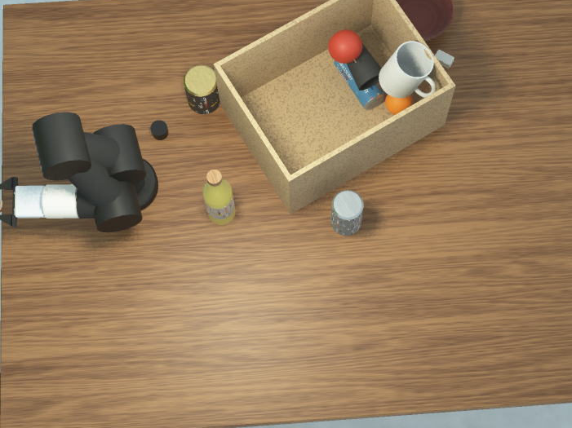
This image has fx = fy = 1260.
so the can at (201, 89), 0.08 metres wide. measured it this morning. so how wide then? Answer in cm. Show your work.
Actual size = 8.0 cm (your figure)
Answer: 8.0 cm
